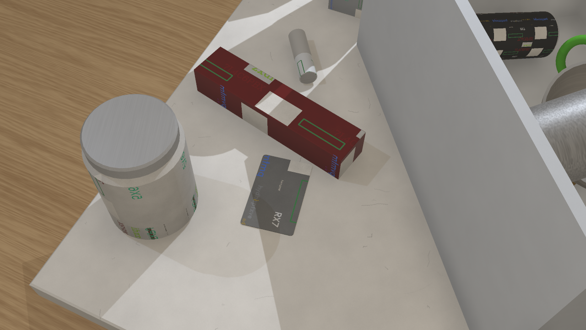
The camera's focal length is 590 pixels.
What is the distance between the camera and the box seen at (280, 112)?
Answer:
Around 611 mm
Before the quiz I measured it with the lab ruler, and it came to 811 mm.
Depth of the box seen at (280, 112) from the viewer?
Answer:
811 mm
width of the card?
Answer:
Around 71 mm
